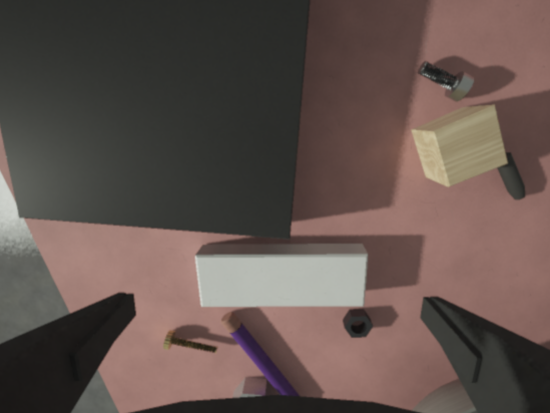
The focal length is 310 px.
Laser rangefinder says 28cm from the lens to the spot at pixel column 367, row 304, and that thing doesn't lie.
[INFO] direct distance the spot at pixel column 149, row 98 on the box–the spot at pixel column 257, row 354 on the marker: 23.6cm.
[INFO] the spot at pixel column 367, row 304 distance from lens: 28cm.
